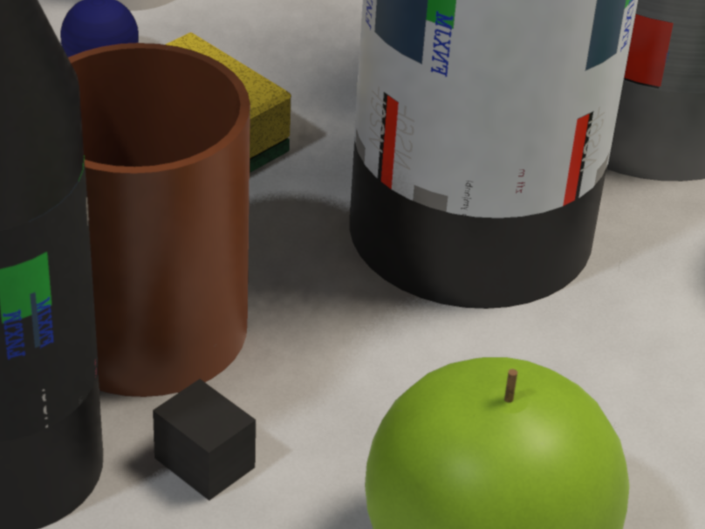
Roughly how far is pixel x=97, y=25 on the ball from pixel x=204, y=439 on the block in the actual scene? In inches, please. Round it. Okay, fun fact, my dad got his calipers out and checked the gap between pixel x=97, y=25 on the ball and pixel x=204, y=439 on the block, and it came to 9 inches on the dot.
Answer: 9 inches
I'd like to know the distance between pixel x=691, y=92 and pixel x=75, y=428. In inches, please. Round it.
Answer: 11 inches
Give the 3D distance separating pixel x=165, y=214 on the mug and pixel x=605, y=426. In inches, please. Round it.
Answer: 6 inches
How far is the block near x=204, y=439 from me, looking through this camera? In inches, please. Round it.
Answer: 20 inches
